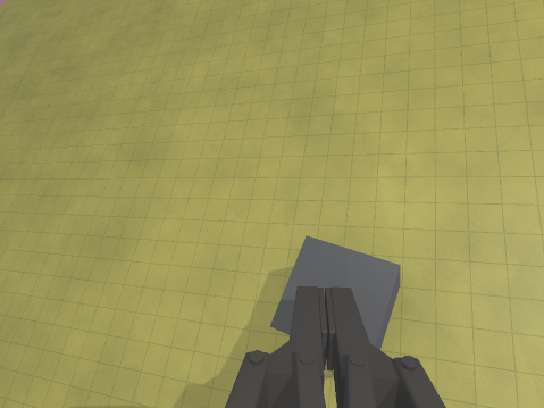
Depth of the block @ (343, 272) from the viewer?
15.2 centimeters
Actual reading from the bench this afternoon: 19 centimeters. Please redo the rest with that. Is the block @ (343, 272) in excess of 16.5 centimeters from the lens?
yes
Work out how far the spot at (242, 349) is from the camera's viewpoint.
25 centimeters
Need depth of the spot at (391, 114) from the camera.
28.8 centimeters
